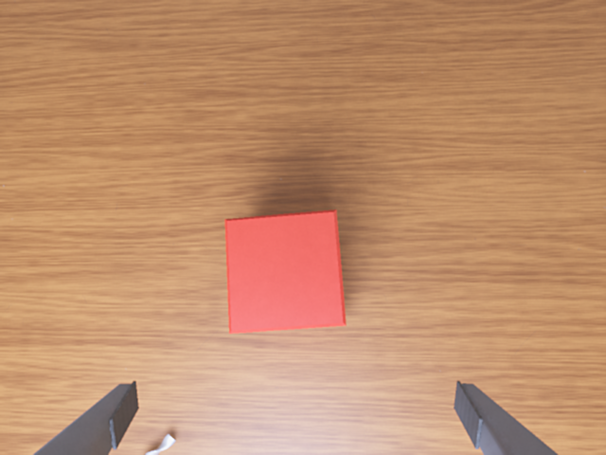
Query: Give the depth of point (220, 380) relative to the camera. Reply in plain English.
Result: The distance from the camera to point (220, 380) is 245 millimetres.
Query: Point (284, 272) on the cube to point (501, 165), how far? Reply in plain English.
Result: Straight-line distance, point (284, 272) on the cube to point (501, 165): 156 millimetres.
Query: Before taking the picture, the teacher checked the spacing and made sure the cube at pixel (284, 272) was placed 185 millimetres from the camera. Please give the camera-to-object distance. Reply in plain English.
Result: The camera is separated from the cube at pixel (284, 272) by 185 millimetres.
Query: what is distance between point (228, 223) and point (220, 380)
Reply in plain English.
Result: The segment joining point (228, 223) and point (220, 380) has a length of 95 millimetres.
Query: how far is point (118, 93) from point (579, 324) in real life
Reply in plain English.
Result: The 3D distance between point (579, 324) and point (118, 93) comes to 302 millimetres.
